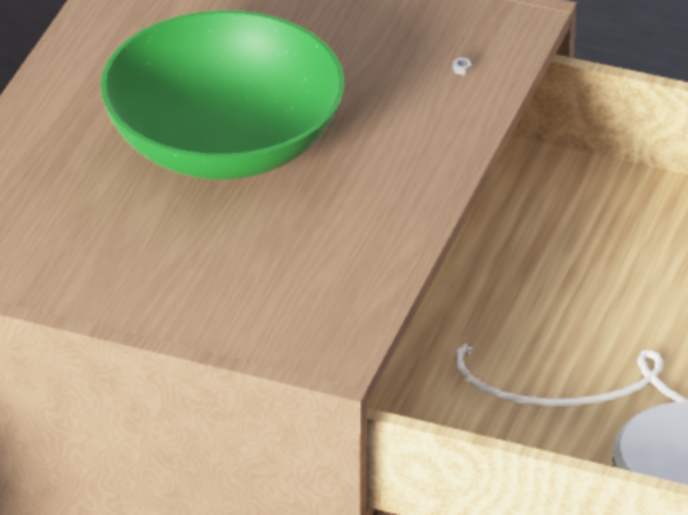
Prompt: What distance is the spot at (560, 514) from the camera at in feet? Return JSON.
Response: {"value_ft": 7.2}

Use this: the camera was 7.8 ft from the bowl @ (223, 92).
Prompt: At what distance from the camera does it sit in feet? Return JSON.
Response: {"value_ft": 7.8}

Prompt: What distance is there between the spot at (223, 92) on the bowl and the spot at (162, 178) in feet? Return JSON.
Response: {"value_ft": 0.3}

